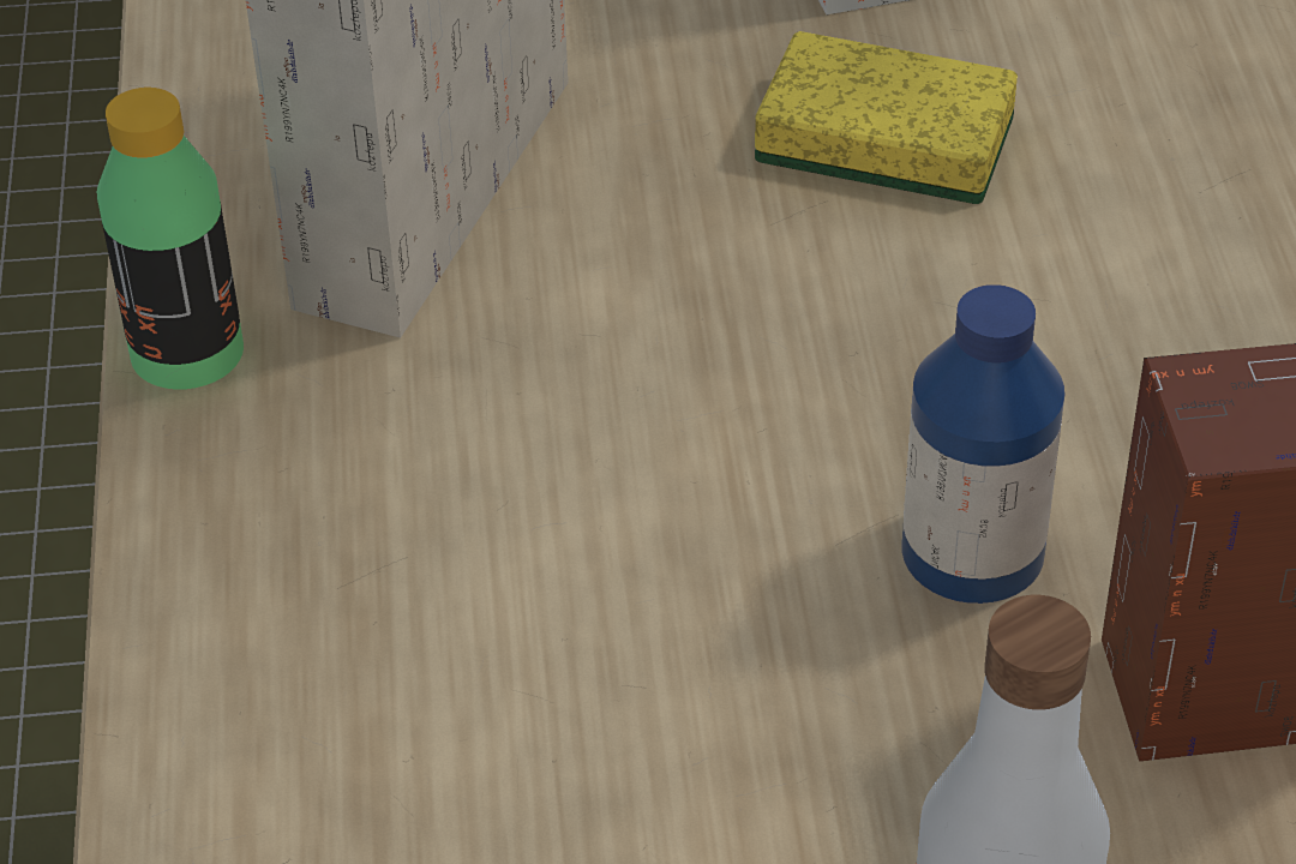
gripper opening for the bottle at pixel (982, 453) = 5.8 cm
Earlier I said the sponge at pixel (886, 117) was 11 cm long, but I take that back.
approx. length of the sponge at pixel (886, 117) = 11.6 cm
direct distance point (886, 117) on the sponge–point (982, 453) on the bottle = 28.9 cm
